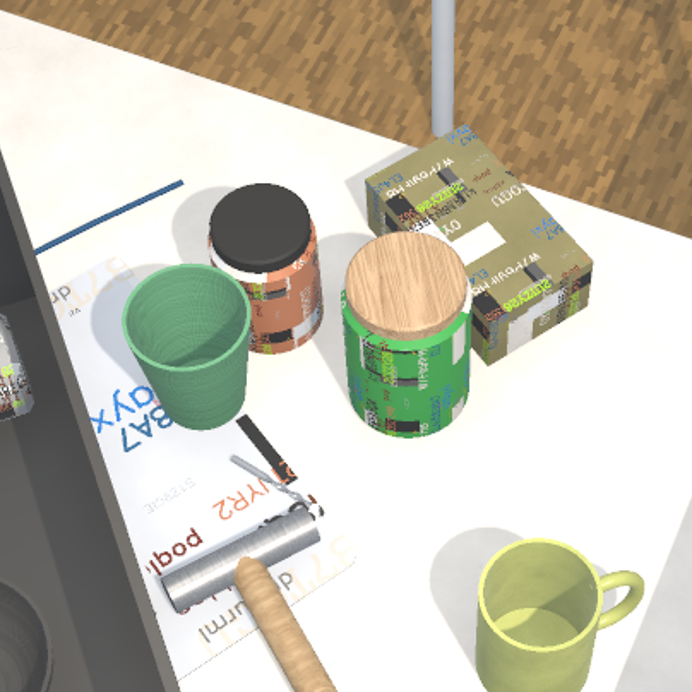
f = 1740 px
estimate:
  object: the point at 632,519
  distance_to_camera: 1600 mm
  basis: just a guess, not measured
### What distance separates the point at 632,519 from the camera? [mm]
1218

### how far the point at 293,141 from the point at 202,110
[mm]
83

